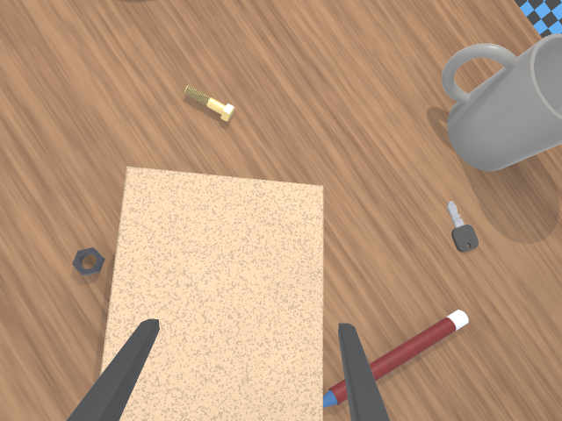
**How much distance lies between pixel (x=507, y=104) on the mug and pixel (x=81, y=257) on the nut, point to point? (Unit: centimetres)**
Around 31.7 cm

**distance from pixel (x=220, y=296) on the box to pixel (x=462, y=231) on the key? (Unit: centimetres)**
Around 22.1 cm

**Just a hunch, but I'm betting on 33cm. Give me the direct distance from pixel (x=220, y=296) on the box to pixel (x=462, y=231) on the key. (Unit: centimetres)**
Around 22.1 cm

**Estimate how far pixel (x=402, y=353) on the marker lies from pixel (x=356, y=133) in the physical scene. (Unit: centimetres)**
Around 17.7 cm

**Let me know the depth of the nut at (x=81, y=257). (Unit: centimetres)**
Around 25.8 cm

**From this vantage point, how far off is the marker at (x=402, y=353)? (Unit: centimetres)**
Around 28.7 cm

